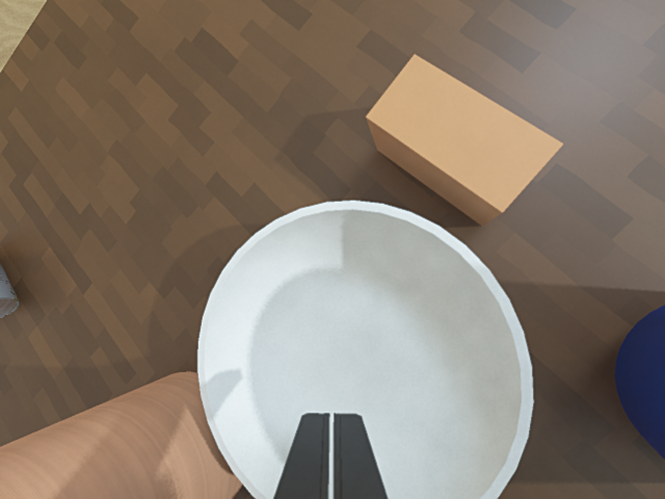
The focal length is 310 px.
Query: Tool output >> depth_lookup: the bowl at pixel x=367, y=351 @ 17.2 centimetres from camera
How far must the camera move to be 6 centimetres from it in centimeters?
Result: 11.2 centimetres
